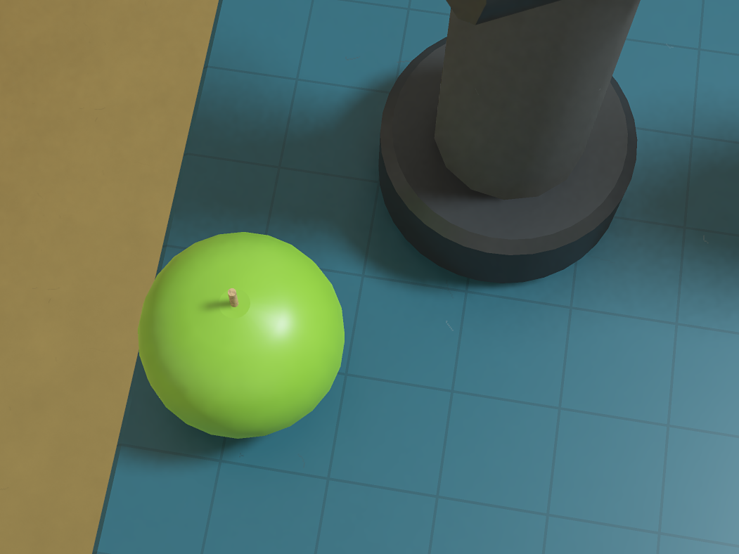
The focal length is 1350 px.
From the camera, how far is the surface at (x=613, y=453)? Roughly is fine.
About 46 cm.
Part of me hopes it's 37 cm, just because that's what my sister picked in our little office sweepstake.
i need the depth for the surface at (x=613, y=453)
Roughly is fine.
About 46 cm.
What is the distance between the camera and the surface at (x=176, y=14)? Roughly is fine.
About 137 cm.
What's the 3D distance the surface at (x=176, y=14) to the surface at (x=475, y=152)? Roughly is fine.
About 99 cm.
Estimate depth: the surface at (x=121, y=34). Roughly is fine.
About 136 cm.
